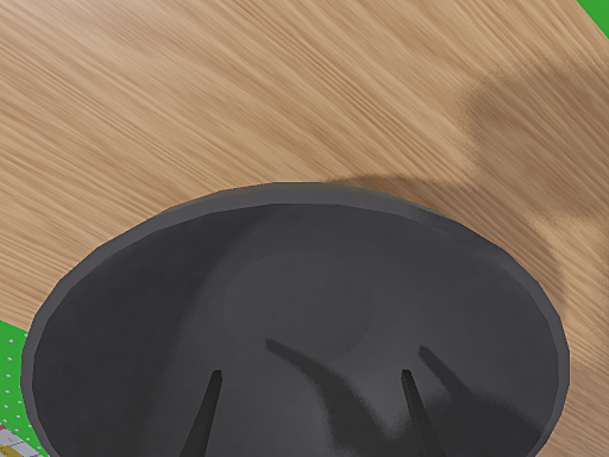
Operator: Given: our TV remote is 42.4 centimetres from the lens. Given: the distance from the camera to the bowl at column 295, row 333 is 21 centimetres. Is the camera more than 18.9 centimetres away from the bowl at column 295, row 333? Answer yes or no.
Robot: Yes
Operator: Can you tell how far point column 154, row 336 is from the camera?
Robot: 18.6 centimetres
